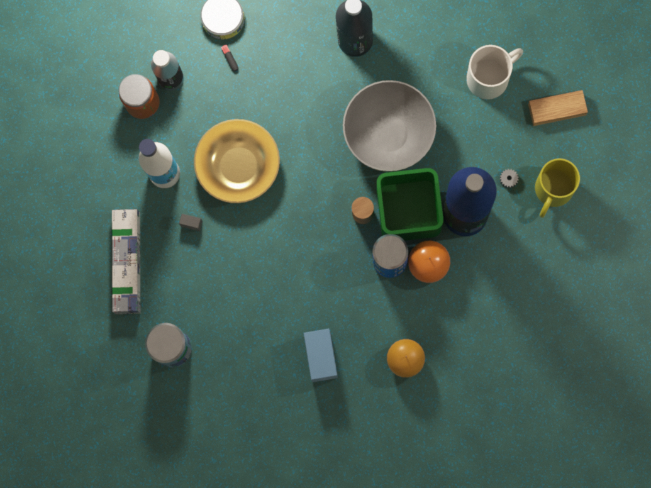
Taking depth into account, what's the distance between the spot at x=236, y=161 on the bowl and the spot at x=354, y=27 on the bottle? 1.2 feet.
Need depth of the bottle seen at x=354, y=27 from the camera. 9.6 feet.
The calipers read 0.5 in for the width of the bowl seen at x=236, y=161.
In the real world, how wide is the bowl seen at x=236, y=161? About 0.5 feet, going by the photo. Is 0.5 in a typo?
